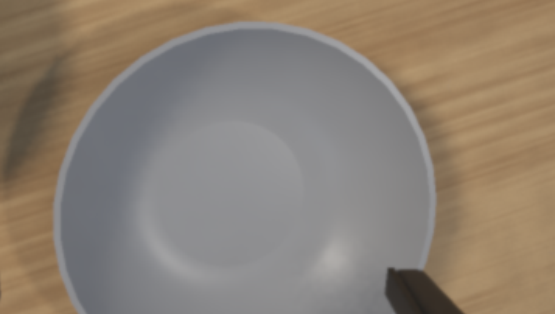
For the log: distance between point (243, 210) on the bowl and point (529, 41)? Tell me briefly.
175 mm or so.
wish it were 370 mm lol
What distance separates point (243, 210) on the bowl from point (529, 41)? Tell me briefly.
175 mm
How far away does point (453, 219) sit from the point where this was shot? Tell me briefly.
Close to 399 mm.
